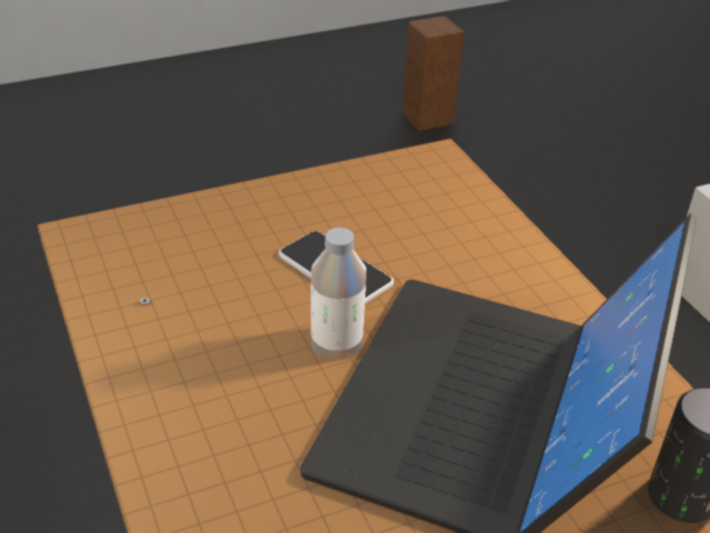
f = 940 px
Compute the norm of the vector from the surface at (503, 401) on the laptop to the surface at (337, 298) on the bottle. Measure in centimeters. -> 20.6
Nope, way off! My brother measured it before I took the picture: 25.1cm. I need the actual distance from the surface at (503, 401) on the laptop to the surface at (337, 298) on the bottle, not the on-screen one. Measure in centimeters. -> 25.1
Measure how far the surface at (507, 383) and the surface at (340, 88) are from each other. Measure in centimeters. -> 322.8
